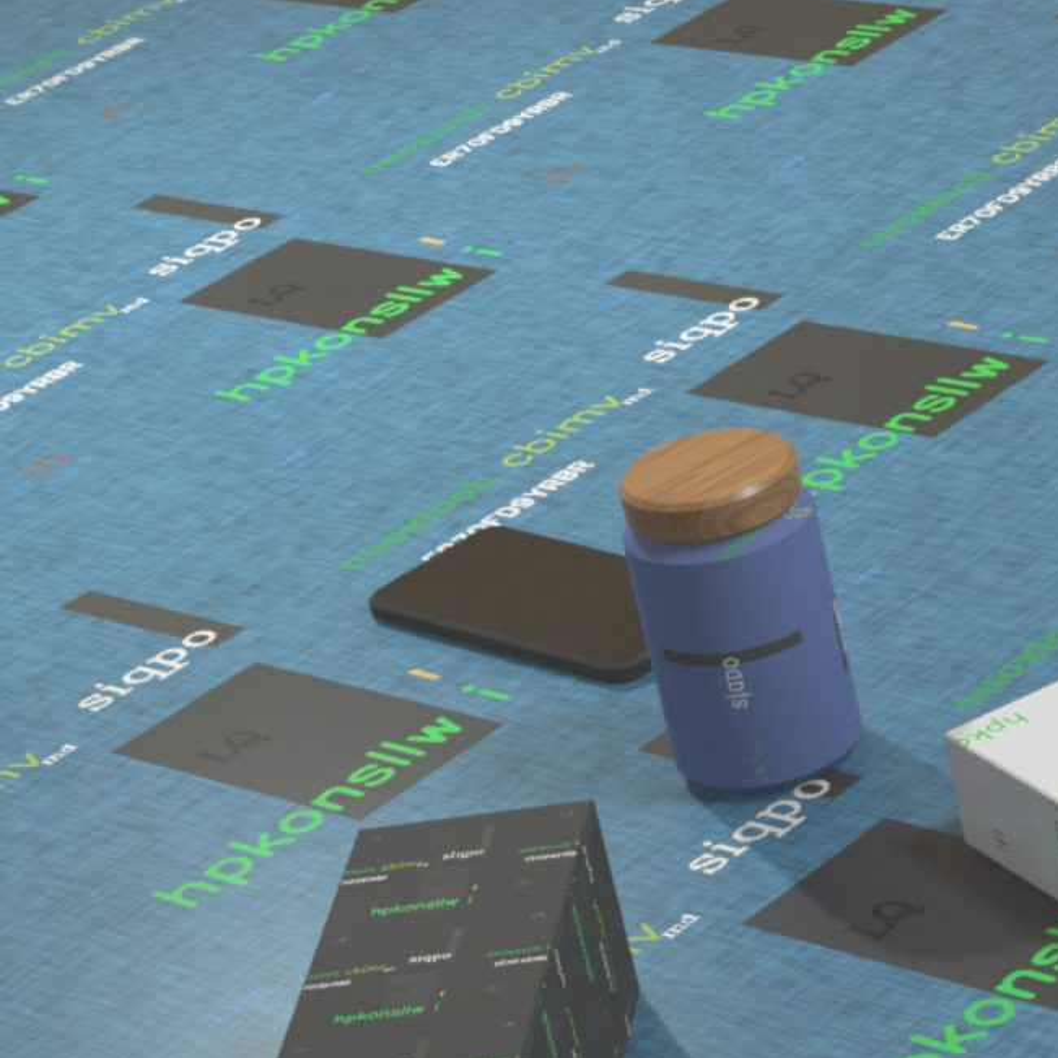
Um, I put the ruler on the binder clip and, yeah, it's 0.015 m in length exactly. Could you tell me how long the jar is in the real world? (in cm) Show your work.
Depth ≈ 161.6 cm
Edge pixels: (699, 433), (777, 790)
Size in the image = √((777 - 699)² + (790 - 433)²) = 365 px
Focal length ≈ 4850 px
Real size = depth · size in the image / focal length = 161.6 · 365 / 4850 = 12.2 cm
